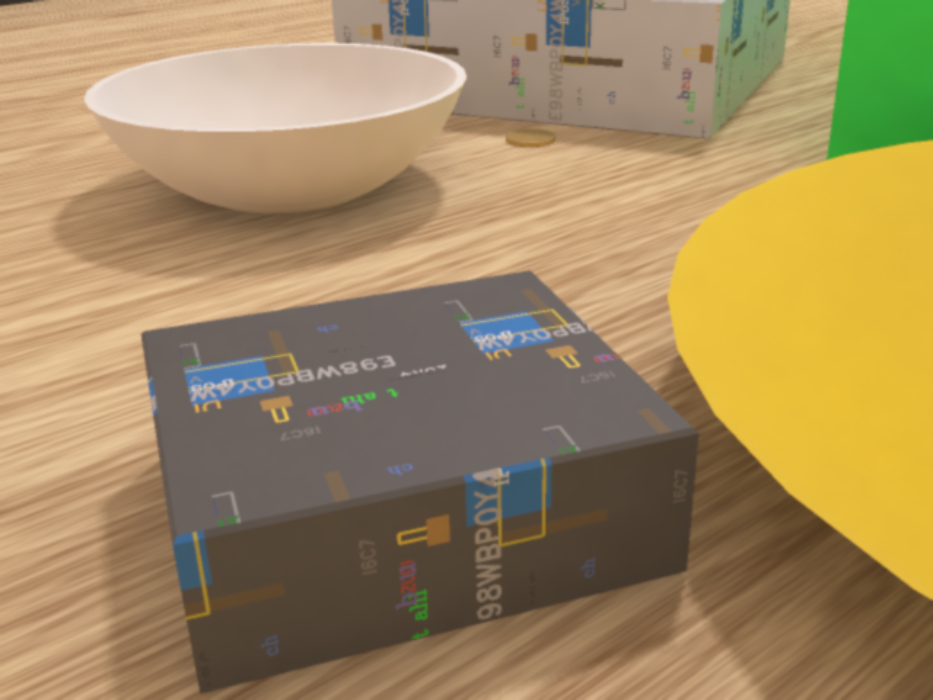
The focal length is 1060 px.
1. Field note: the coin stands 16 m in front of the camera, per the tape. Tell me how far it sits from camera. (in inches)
About 15.8 inches, going by the photo. Is 16 m a typo?
